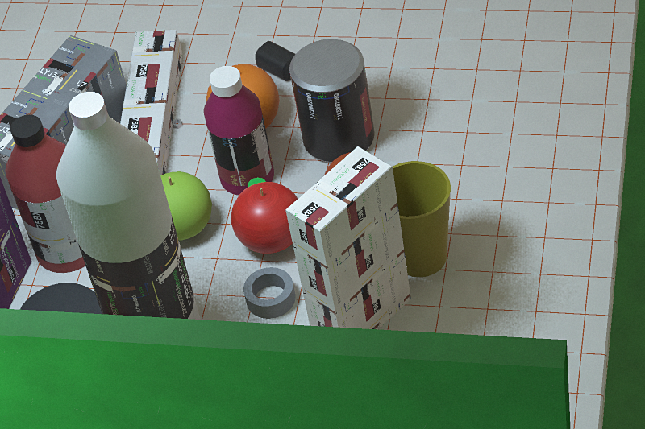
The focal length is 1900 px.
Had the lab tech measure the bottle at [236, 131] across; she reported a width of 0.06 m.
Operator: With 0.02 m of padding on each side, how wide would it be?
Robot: Going by the figure you gave, it's 0.1 m.
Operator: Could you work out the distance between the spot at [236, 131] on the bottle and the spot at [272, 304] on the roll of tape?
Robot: Straight line: 0.19 m.
